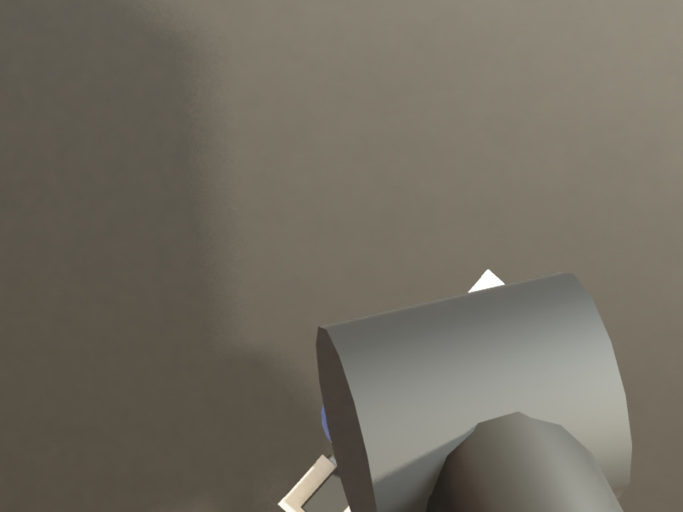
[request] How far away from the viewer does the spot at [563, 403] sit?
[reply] 43.8 centimeters
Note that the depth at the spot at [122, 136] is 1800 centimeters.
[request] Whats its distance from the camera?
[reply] About 114.8 centimeters, going by the photo. Is 1800 centimeters a typo?
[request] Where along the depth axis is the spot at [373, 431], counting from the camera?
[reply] 43.2 centimeters
